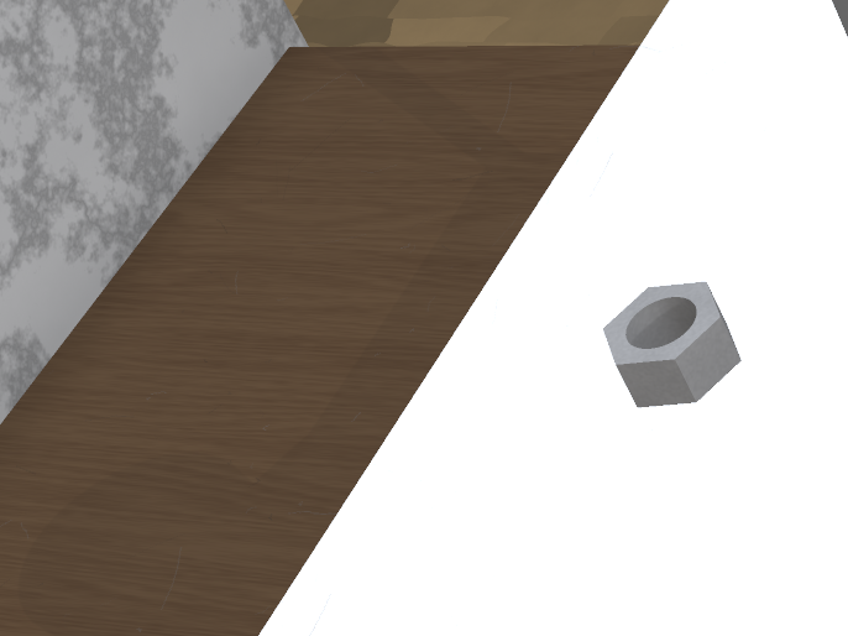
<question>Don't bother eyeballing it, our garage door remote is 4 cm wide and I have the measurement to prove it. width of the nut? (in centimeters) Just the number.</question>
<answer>2</answer>
